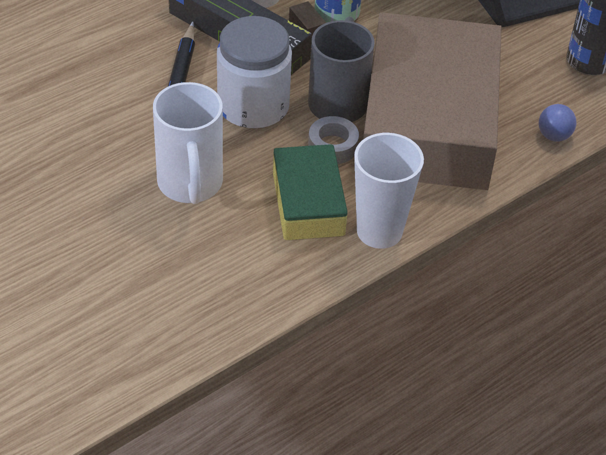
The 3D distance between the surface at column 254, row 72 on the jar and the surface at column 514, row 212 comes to 0.31 meters.
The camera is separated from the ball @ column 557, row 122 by 1.43 meters.
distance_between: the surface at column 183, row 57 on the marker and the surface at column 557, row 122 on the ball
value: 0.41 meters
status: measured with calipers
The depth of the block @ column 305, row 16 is 1.53 meters.
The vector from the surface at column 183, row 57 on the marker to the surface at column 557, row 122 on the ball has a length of 0.41 meters.
